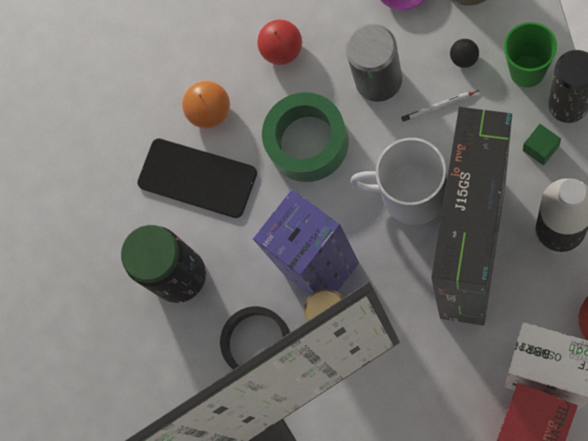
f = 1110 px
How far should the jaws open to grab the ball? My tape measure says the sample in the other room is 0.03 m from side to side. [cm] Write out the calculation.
Distance from the camera ≈ 150.4 cm
Opposite edges: (450, 53), (478, 53)
Apparent span = 478 − 450 = 28 px
True span = distance from the camera × apparent span / focal length = 150.4 × 28 / 1110 = 3.8 cm
